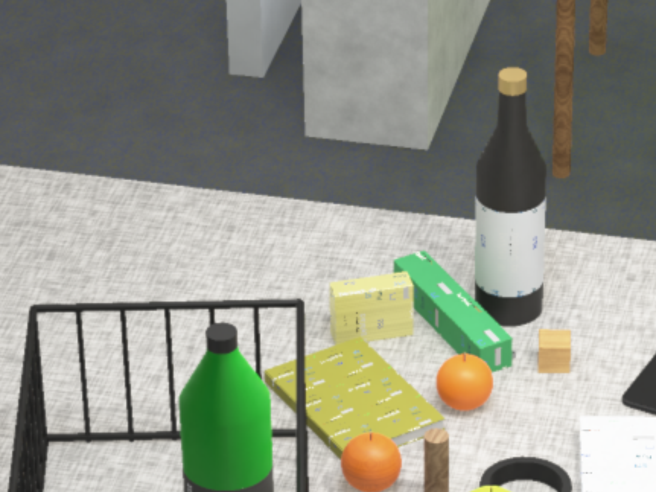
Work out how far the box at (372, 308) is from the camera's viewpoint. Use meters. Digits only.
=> 3.5
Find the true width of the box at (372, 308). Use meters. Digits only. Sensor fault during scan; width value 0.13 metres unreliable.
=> 0.09
